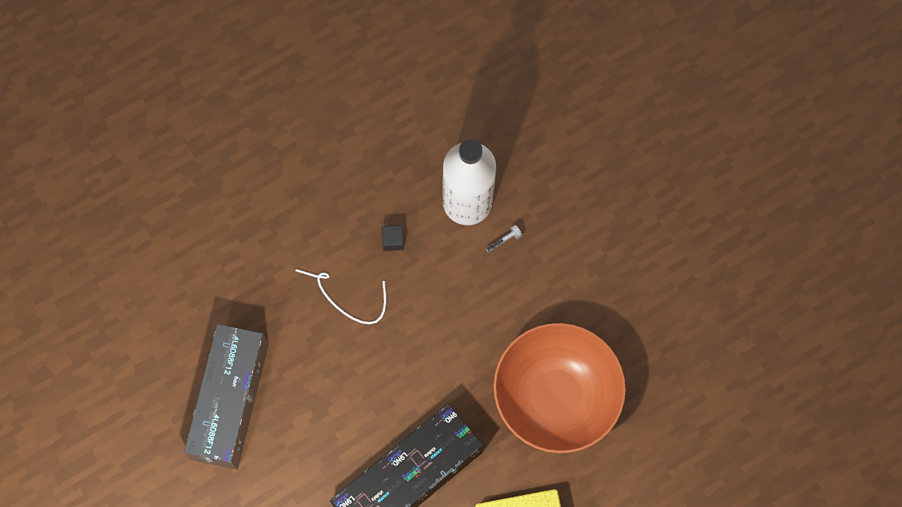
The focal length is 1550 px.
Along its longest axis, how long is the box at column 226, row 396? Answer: 0.6 feet
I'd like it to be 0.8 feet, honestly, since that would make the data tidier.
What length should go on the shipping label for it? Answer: 0.6 feet
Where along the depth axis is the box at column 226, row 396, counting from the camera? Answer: 6.7 feet
